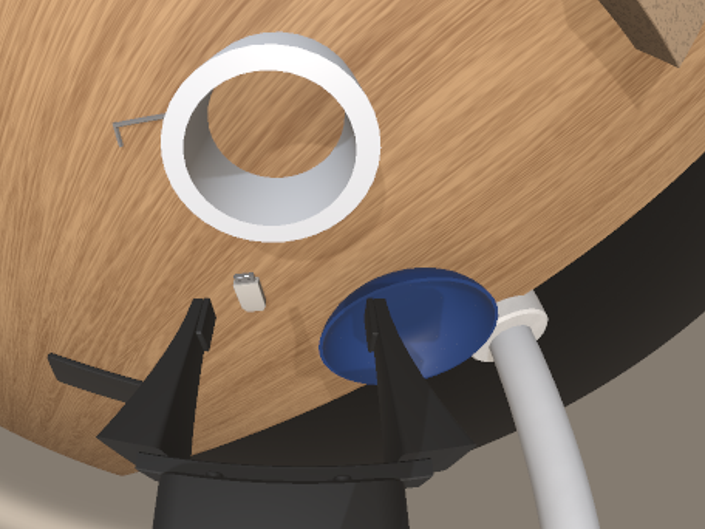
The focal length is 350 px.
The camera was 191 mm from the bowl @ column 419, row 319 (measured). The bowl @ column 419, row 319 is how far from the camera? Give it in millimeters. According to the information above, 191 mm.
